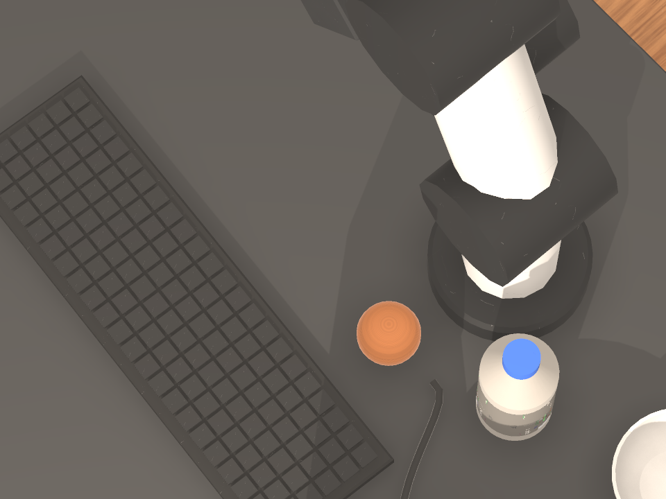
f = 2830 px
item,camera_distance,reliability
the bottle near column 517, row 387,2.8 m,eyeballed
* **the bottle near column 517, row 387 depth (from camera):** 2.24 m
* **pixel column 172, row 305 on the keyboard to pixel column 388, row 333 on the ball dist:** 0.19 m
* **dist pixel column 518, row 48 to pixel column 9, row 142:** 0.55 m
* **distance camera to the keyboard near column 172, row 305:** 2.37 m
